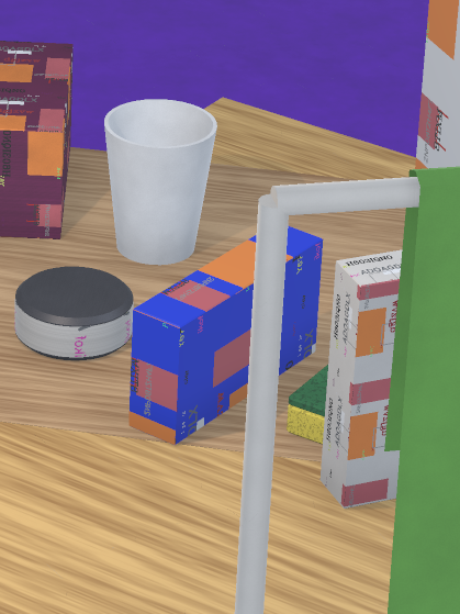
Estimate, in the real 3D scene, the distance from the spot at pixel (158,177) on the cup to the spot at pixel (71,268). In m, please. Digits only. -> 0.1
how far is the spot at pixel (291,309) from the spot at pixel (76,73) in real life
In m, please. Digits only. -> 2.42
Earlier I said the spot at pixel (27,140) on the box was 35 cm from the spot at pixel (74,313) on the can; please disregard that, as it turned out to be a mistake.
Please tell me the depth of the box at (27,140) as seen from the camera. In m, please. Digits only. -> 2.31
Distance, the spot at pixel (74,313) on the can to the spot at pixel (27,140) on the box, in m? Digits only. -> 0.19
